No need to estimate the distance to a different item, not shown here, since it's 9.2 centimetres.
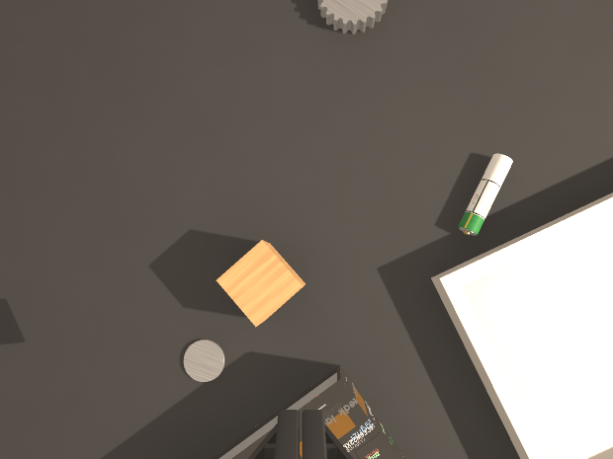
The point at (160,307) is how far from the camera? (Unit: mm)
256

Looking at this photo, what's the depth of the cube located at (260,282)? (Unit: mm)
225

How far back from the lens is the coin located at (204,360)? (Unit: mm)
250

